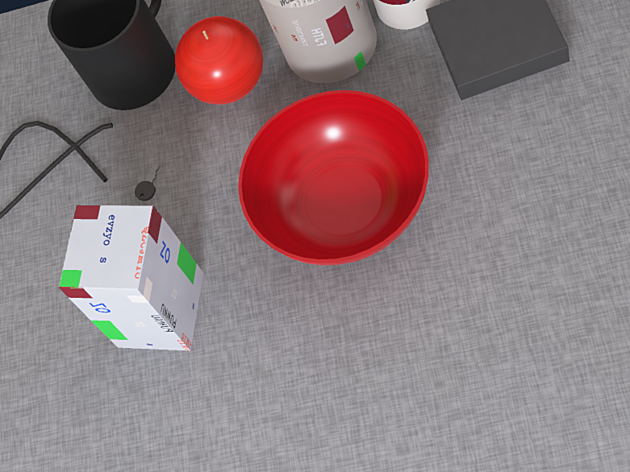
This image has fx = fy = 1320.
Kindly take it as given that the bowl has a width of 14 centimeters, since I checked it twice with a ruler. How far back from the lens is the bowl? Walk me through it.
Actual size = 14.0 cm (your figure)
Endpoints: (239, 177), (427, 177)
Apparent size = 427 − 239 = 188 px
Depth = focal length × actual size / apparent size = 1320 × 14.0 / 188 = 98.3 cm
